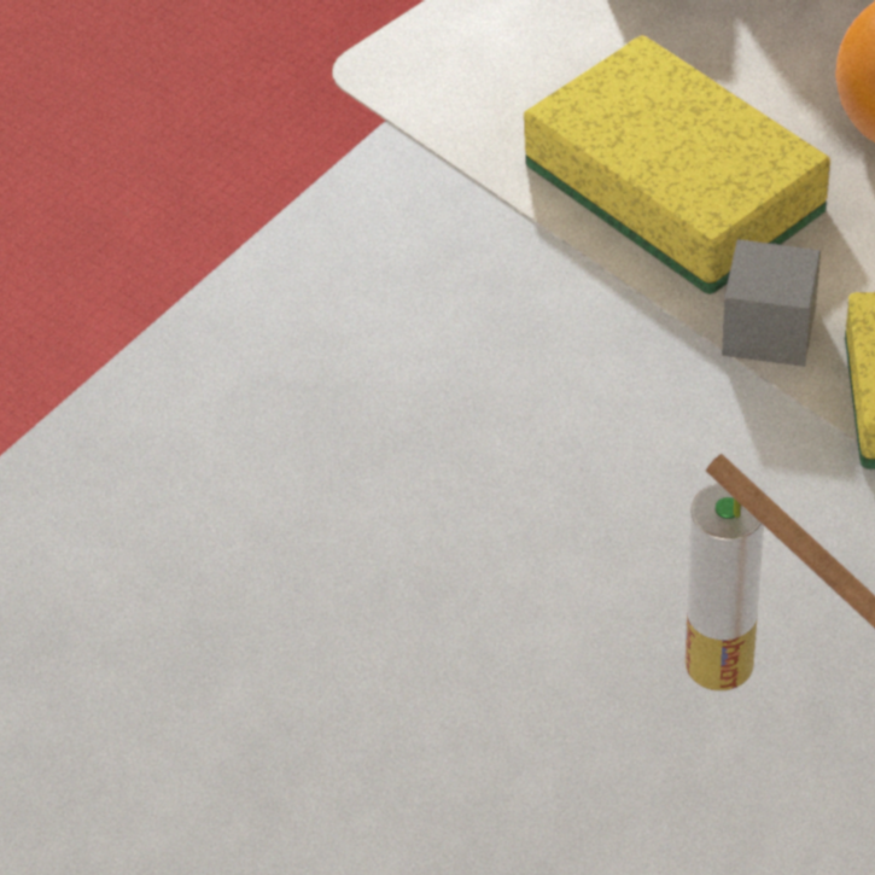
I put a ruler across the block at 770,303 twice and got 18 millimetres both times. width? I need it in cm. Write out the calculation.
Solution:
Real size ≈ 1.8 cm, as given
No estimate is needed, so the answer is 1.8 cm.
